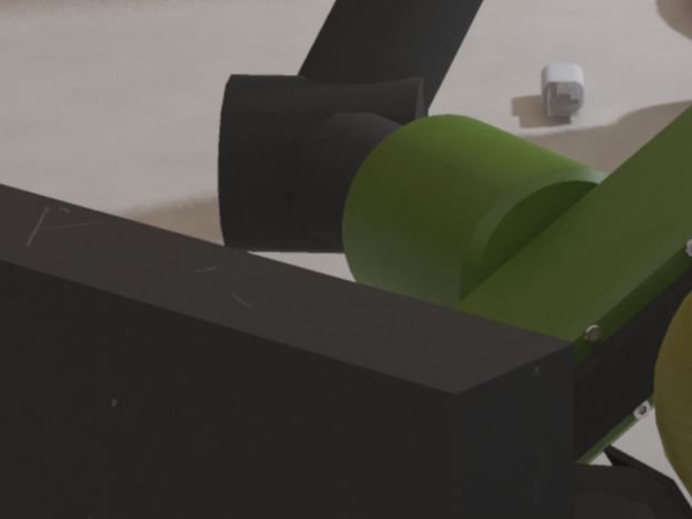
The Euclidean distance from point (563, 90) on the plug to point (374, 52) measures 29cm.
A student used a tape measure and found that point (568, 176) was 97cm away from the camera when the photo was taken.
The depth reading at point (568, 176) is 97cm.
